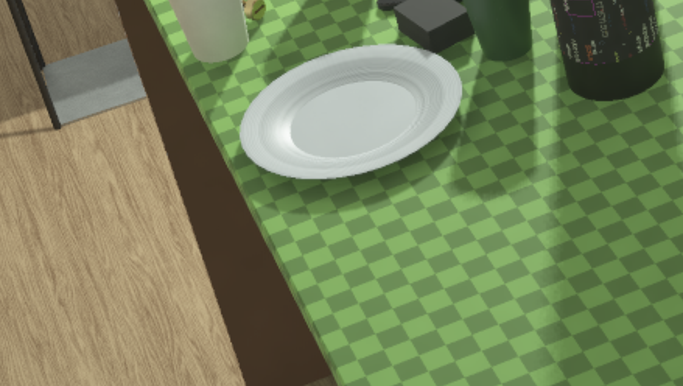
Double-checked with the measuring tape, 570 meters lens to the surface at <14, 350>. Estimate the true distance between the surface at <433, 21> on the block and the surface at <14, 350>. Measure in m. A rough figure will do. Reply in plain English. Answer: I'd say 1.4 meters.
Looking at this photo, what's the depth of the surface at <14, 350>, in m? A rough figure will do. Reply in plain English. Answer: That 570 meters doesn't fit this picture. I'd estimate 3.4 meters.
